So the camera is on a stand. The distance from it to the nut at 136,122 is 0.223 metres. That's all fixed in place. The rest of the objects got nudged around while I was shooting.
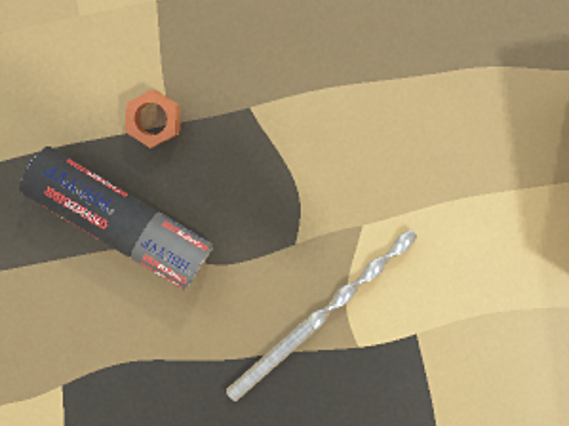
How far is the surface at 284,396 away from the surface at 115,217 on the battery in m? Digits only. 0.058
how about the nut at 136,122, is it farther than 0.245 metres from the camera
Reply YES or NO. NO
